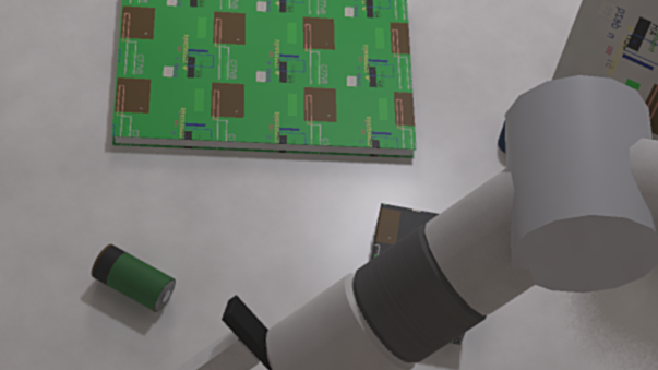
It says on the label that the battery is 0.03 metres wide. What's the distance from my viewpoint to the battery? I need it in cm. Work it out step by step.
Physical size = 3.0 cm, as given
Opposite edges: (124, 293), (142, 261)
Apparent size = √((142 − 124)² + (293 − 261)²) = 37 px
Focal length ≈ 1270 px
Depth = focal length × physical size ÷ apparent size = 1270 × 3.0 ÷ 37 = 103.0 cm
